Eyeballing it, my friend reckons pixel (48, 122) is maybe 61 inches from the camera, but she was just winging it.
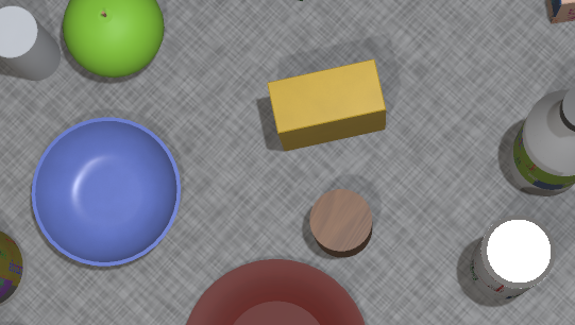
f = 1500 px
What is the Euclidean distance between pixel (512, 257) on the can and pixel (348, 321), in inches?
7
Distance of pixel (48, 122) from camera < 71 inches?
yes
